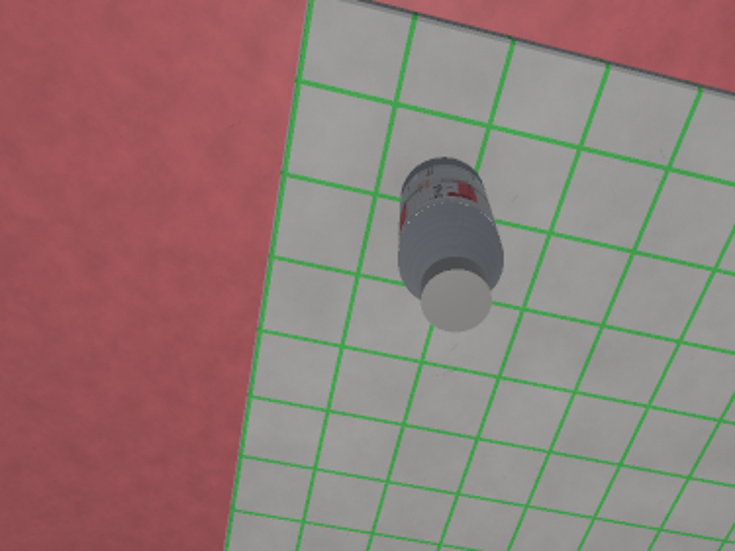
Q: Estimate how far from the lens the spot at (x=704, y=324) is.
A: Around 16.6 in
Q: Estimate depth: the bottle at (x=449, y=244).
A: Around 11.5 in
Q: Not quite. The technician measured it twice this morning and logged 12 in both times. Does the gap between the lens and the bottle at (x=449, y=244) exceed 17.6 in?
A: Nope
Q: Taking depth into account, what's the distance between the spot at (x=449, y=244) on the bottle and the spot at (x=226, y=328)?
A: Around 51.4 in
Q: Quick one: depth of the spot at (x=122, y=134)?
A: Around 53.8 in
